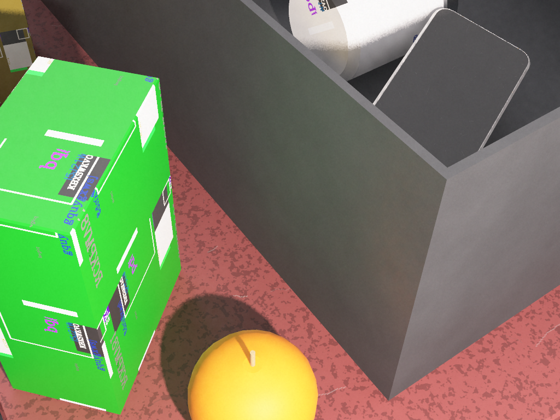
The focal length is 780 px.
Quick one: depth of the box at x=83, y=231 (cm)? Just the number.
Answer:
31
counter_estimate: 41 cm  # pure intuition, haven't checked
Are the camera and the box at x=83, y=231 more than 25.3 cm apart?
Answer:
Yes
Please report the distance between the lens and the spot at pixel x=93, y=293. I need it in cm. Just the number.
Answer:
33.4
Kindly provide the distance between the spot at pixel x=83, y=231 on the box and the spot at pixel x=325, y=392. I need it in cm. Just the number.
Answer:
17.5
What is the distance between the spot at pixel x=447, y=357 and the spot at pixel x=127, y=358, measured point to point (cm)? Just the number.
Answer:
17.3
